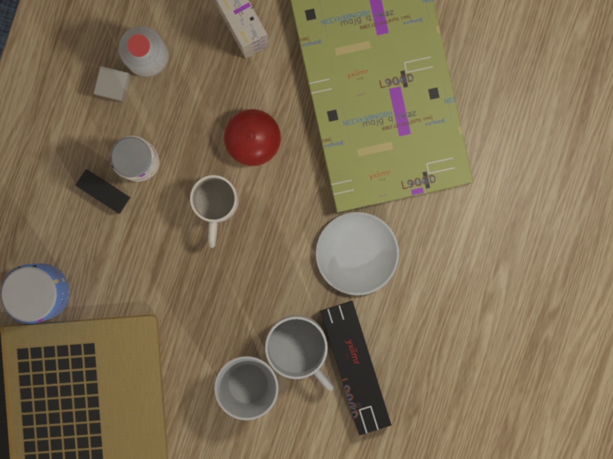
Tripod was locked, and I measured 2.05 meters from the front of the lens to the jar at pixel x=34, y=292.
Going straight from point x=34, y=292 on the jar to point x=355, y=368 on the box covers 0.34 meters.
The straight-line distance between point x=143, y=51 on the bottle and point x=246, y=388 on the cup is 0.37 meters.
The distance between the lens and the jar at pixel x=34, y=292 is 2.05 meters.
